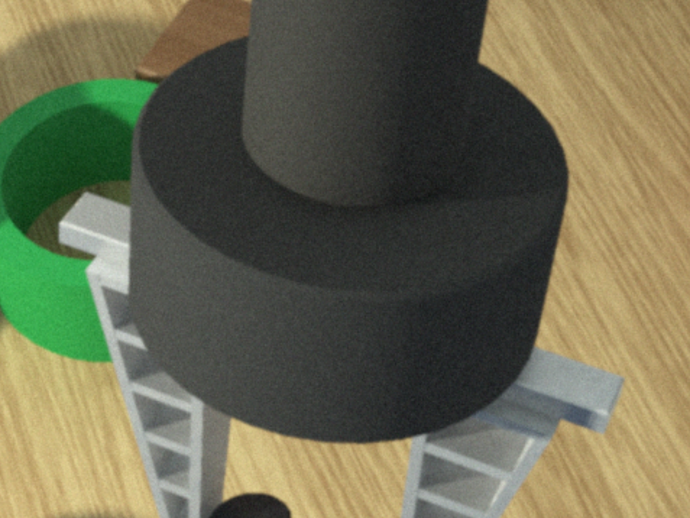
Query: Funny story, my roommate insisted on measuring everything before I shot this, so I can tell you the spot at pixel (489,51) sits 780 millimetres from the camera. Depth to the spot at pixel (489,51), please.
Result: 780 millimetres
